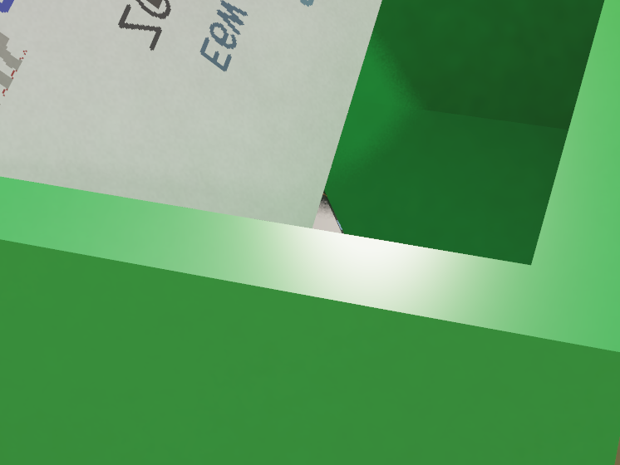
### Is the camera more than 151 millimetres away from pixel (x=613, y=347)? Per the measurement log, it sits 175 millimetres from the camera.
Yes

